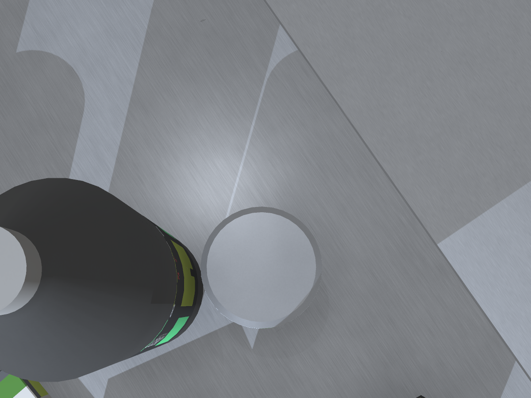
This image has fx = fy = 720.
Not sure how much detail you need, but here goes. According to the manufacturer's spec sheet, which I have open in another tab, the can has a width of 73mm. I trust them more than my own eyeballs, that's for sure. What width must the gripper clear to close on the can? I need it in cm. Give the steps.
Real span ≈ 7.3 cm (given)
So the width is 7.3 cm.
